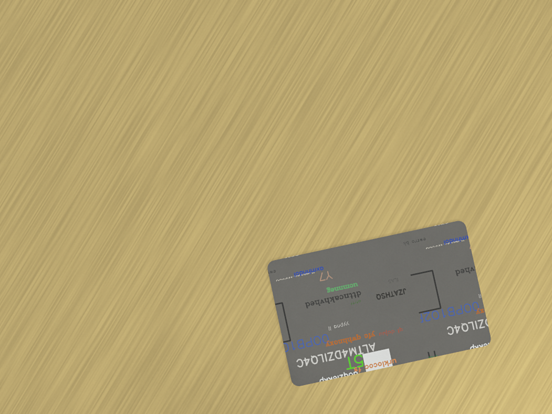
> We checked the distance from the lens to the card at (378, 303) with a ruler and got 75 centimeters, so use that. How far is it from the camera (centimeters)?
75 centimeters
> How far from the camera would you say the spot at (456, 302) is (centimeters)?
around 75 centimeters
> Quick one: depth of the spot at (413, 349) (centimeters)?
around 74.8 centimeters
